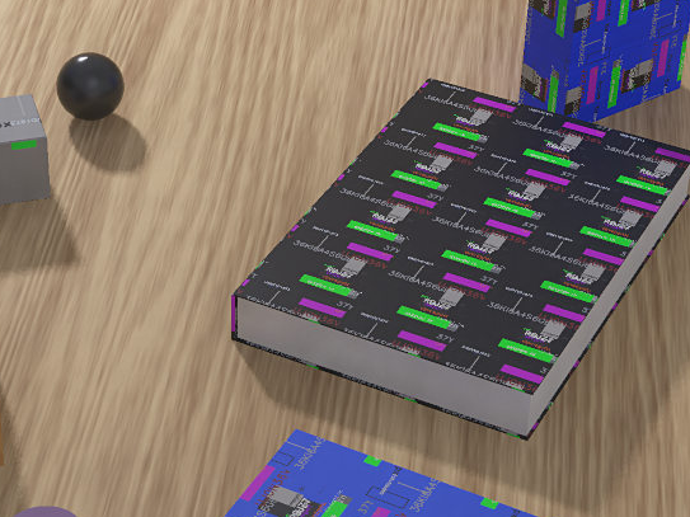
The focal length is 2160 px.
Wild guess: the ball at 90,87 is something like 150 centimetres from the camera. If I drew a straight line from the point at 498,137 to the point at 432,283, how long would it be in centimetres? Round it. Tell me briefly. Close to 14 centimetres.
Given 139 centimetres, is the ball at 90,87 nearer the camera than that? Yes
